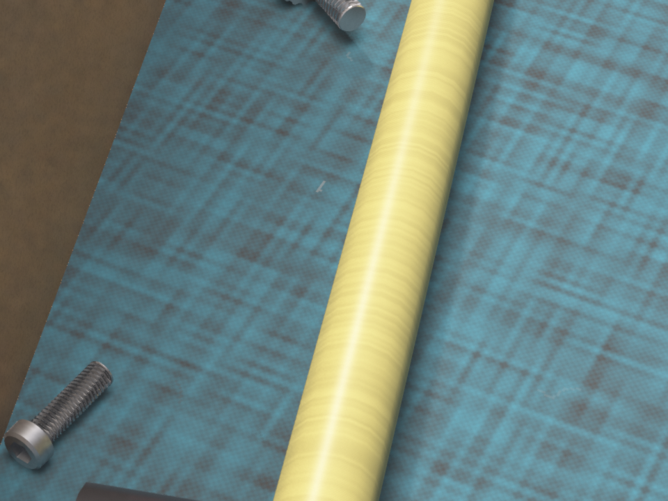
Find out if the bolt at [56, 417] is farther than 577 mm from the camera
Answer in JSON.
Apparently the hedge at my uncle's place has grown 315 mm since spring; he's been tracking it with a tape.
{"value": false}

